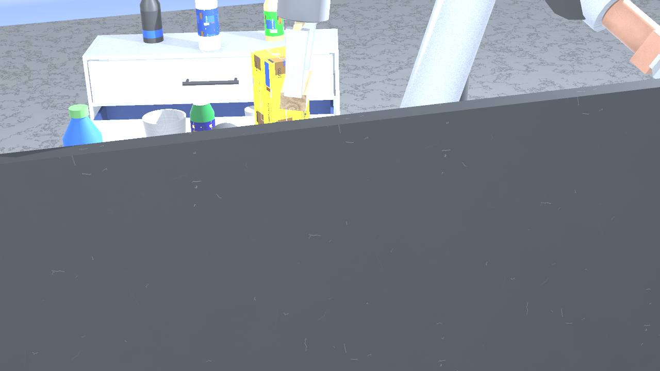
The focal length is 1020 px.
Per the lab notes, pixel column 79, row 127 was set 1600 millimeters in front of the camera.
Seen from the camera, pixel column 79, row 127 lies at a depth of 1600 millimeters.
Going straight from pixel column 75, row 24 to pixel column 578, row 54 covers 2803 millimeters.
